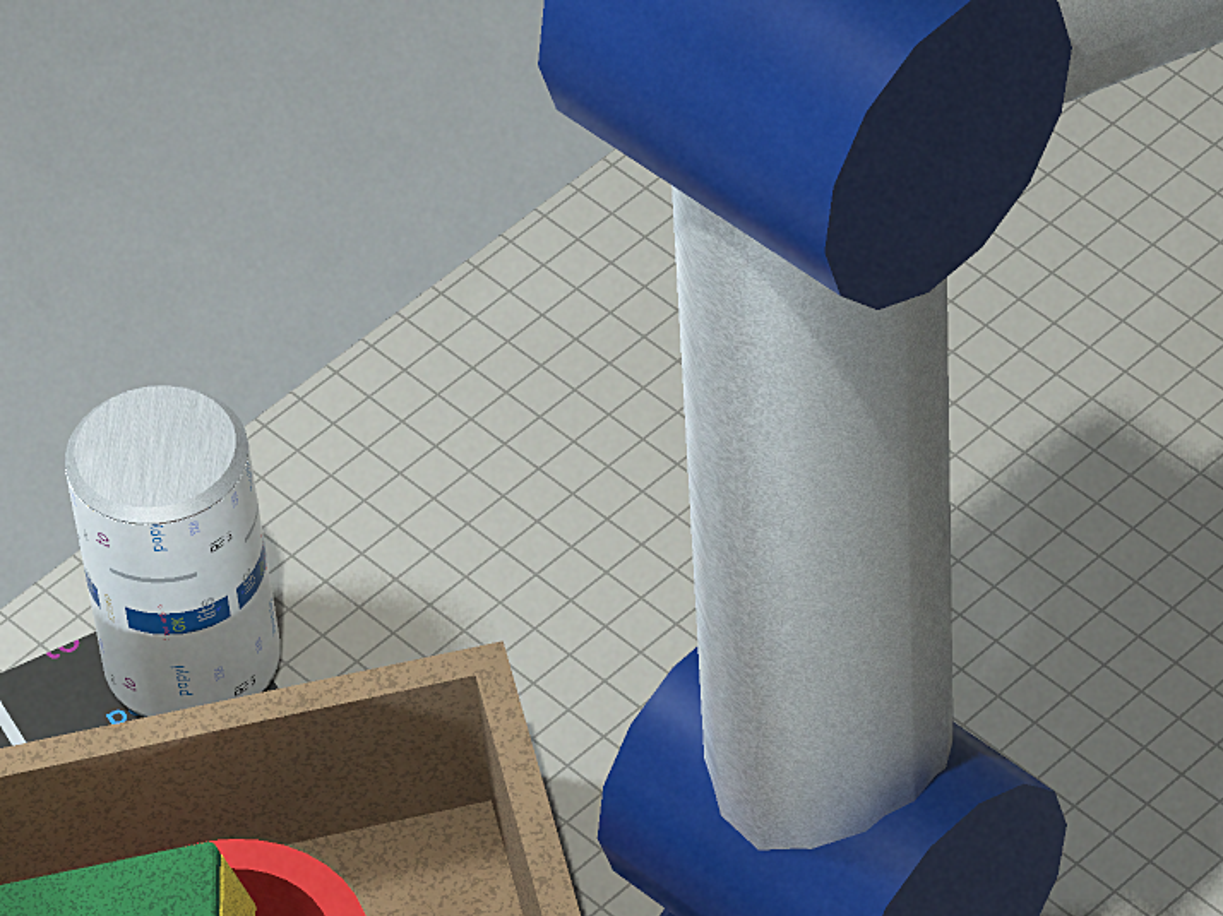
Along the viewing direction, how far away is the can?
Estimated at 241 cm.

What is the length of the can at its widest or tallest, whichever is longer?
It measures roughly 12 cm.

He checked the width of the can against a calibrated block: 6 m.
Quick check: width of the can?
About 6 cm, going by the photo. Is 6 m a typo?

